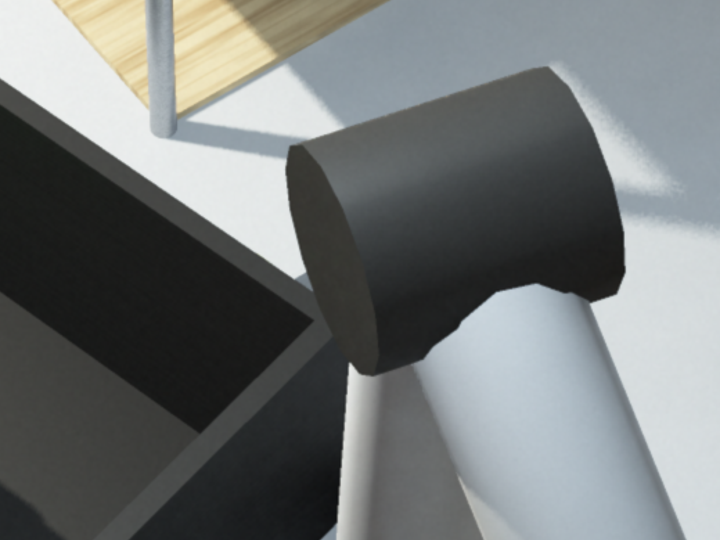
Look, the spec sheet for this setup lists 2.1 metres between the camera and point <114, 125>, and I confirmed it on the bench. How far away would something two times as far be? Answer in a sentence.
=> It works out to 4.2 metres.
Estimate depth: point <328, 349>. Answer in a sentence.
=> The range from the camera to point <328, 349> is 1.82 metres.
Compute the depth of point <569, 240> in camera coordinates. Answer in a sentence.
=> Along the camera's viewing axis, point <569, 240> is 1.37 metres out.
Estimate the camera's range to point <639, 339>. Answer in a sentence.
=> Seen from the camera, point <639, 339> lies at a depth of 2.03 metres.
